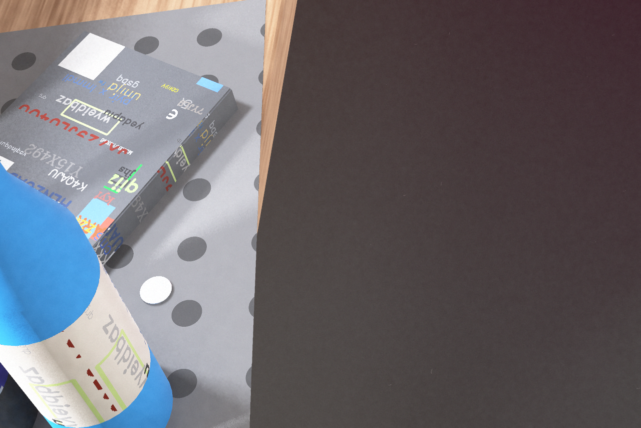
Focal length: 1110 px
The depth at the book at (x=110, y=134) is 66.3 cm.
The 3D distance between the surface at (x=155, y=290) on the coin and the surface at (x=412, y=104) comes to 132.9 cm.
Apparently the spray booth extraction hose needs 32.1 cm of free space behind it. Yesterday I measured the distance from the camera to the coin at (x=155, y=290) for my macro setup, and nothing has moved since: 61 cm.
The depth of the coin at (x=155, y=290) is 61 cm.
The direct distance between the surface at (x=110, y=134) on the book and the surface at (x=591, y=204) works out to 118 cm.
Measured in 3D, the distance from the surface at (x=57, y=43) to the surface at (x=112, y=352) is 32.2 cm.
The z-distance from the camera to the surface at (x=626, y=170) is 174.1 cm.
